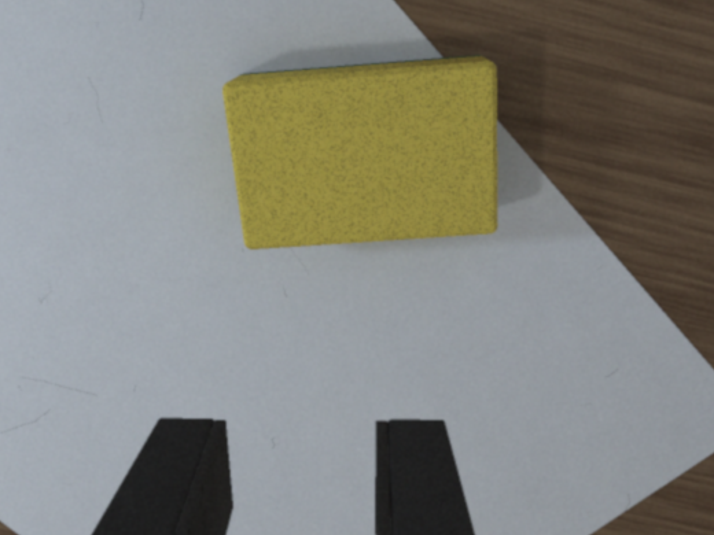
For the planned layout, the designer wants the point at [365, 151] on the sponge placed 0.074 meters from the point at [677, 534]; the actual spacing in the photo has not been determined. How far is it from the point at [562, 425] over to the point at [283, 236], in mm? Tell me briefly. Looks like 182 mm.
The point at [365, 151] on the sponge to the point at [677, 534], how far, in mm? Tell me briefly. Around 282 mm.
